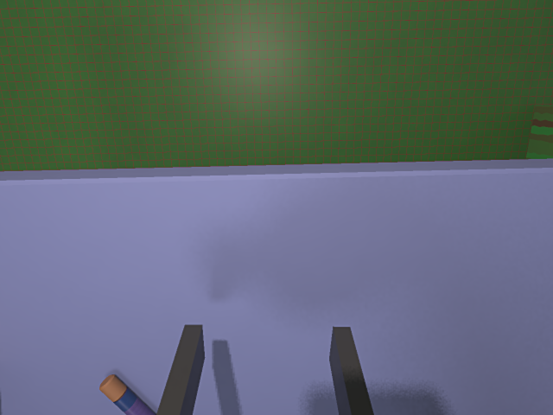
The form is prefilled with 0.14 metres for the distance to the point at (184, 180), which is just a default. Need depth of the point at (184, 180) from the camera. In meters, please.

0.172 metres

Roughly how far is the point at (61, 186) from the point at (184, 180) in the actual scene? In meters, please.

0.059 metres

